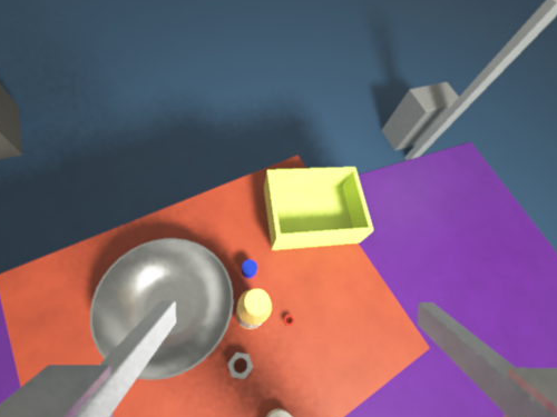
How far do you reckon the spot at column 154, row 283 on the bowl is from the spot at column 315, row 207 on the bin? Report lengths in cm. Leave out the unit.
31.5
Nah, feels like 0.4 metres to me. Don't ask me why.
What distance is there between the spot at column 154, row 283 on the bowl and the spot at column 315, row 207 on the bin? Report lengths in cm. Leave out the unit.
31.5
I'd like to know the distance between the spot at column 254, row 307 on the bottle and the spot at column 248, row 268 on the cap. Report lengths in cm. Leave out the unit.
12.9
